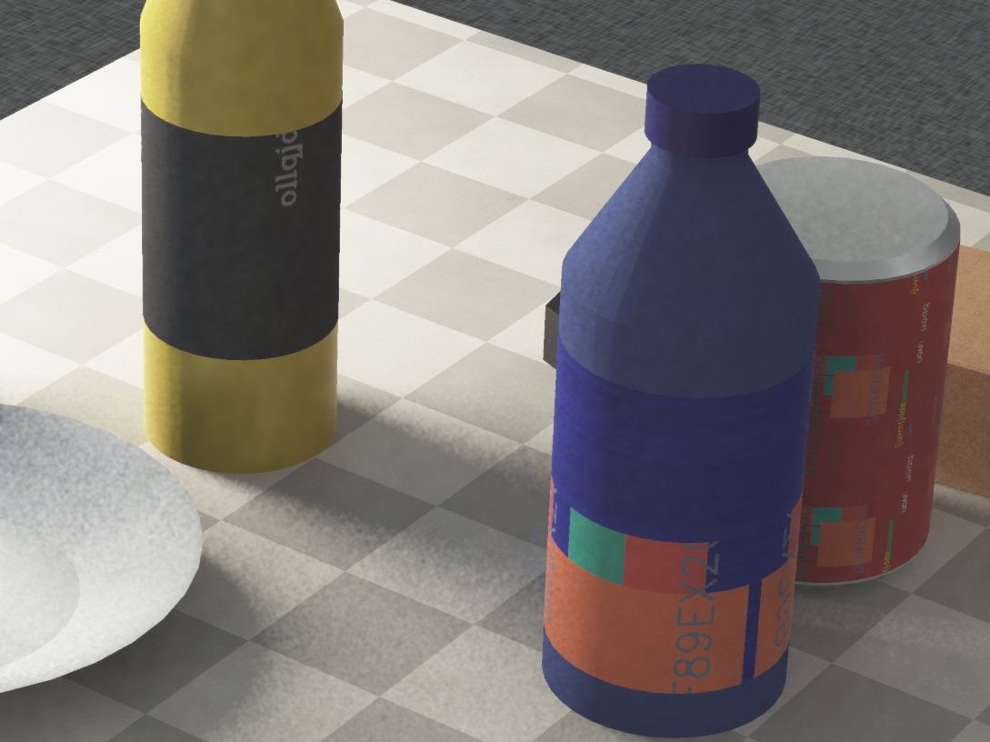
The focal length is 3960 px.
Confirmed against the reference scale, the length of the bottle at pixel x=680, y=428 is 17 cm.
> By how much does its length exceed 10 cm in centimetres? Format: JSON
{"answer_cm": 7}
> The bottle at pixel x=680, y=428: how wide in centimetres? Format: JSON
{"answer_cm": 6.2}
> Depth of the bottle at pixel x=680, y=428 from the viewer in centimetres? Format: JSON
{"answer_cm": 94}
